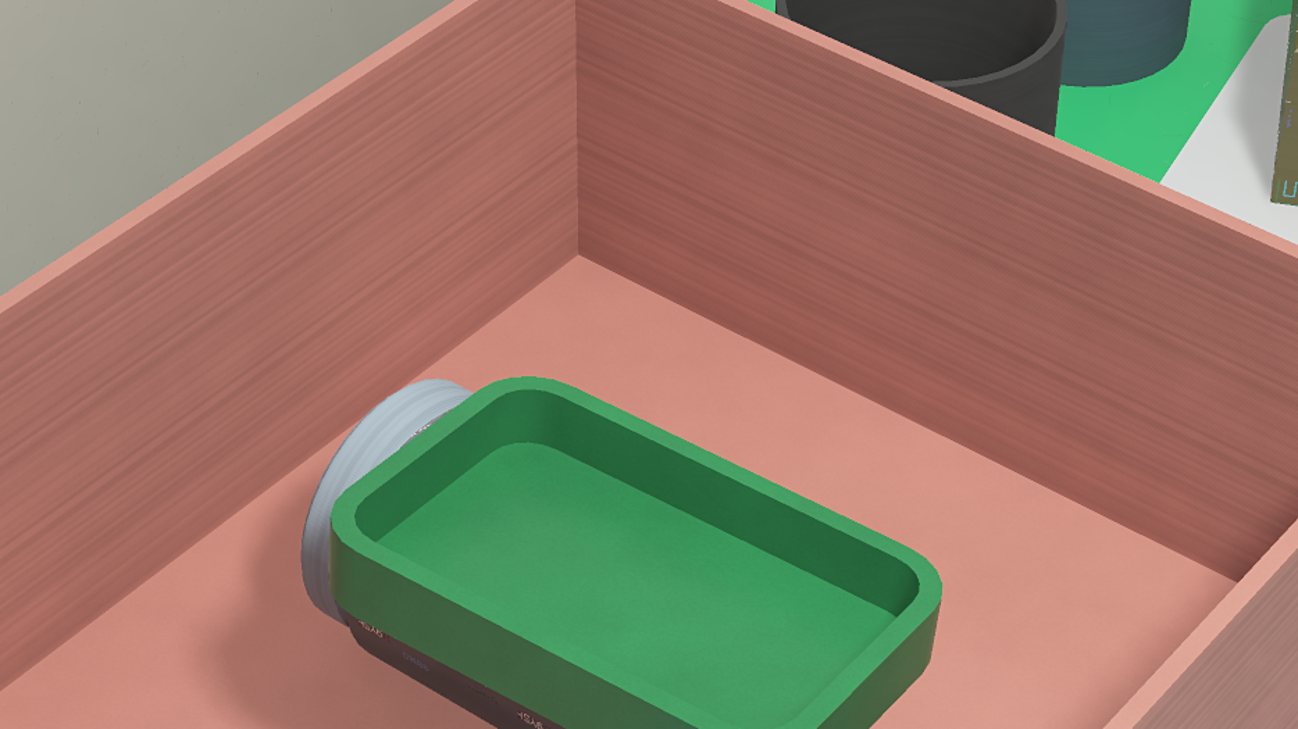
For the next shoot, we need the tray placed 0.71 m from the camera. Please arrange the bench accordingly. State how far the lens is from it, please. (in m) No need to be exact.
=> 0.78 m.
